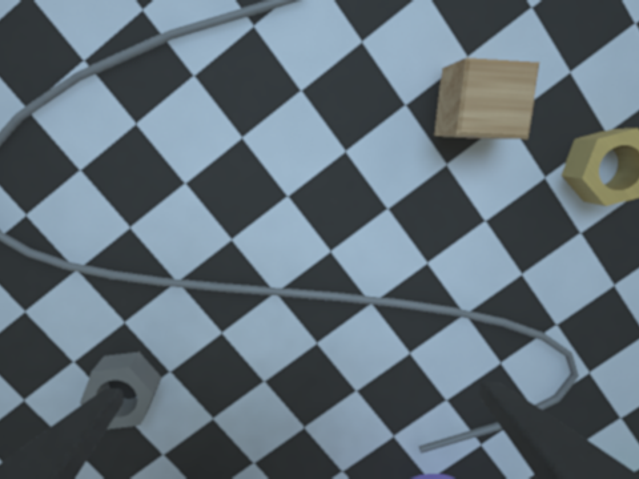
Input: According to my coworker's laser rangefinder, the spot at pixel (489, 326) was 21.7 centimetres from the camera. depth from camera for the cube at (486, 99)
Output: Approximately 16.9 centimetres
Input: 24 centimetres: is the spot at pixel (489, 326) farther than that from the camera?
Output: No
